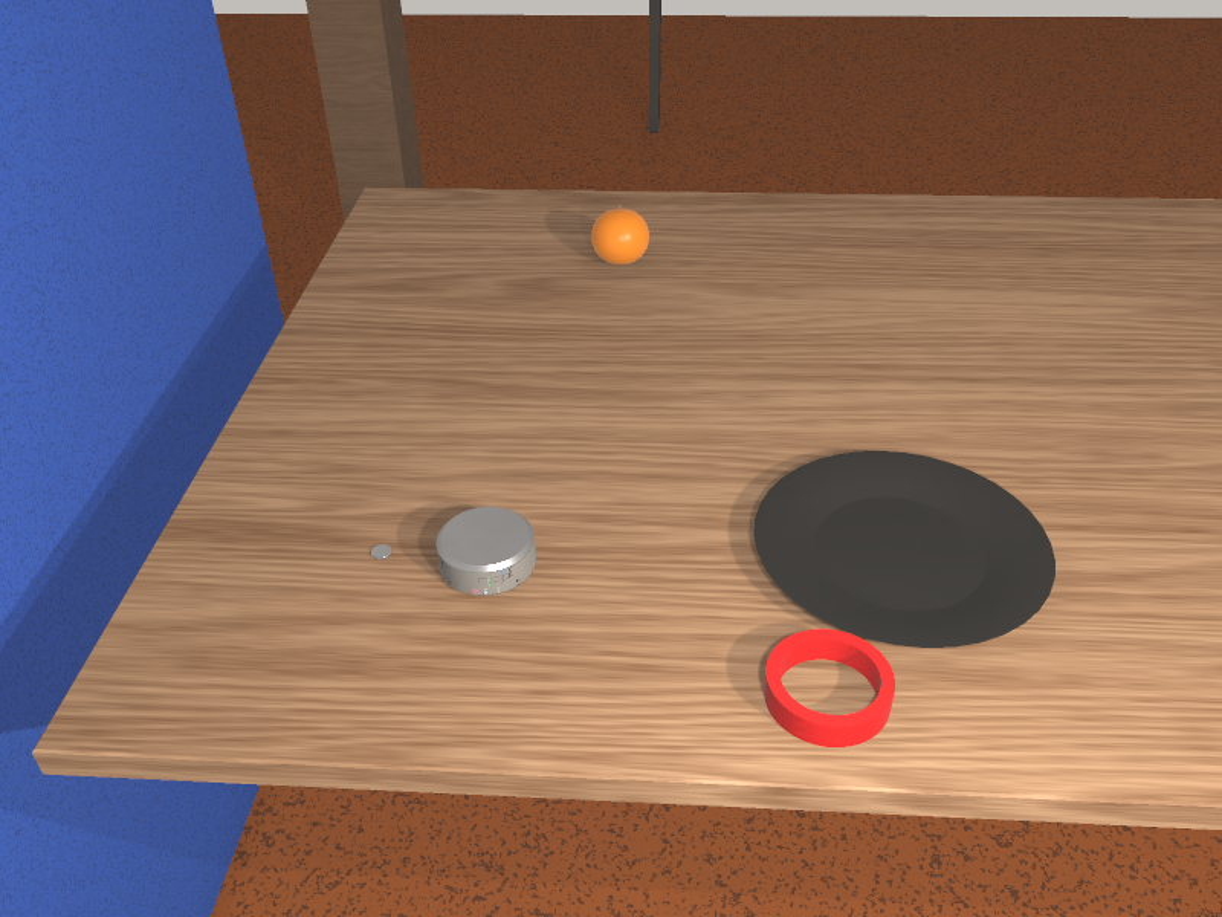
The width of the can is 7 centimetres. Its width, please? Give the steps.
Physical size ~ 7.0 cm (as stated)
So the width is 7.0 cm.
